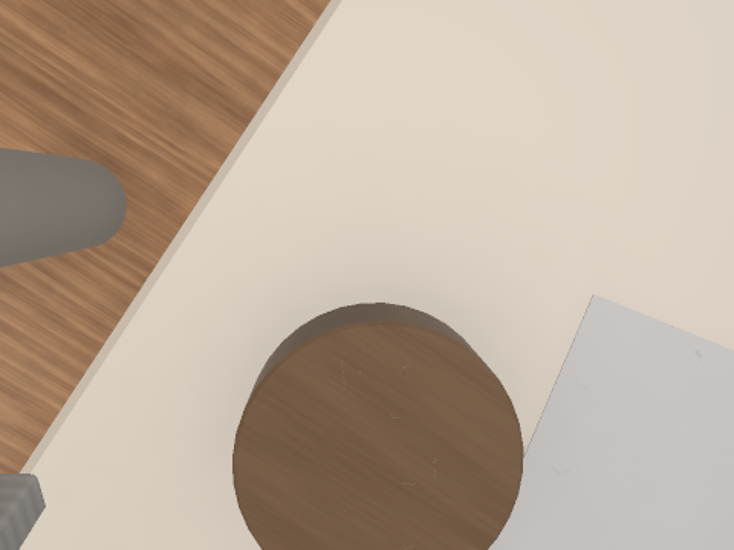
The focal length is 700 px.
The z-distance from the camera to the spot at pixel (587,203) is 13 cm.
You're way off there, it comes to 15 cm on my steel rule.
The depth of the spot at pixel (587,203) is 15 cm.
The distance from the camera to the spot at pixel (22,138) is 80 cm.
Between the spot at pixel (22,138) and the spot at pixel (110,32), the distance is 15 cm.
